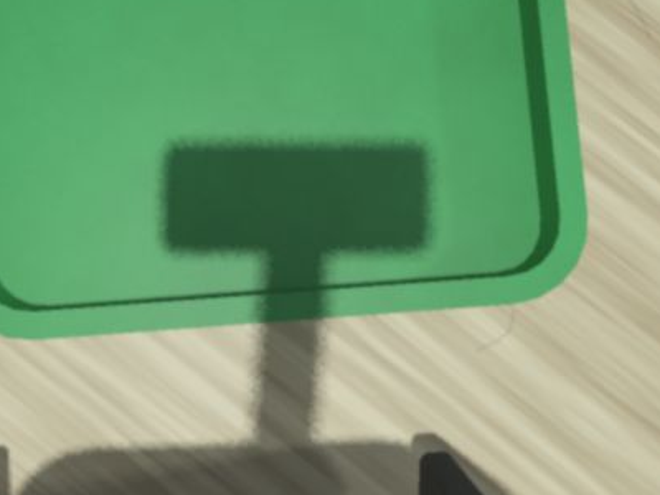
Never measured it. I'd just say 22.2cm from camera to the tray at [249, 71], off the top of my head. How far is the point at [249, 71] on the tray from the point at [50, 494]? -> 11.6cm.
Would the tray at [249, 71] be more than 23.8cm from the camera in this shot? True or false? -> False.
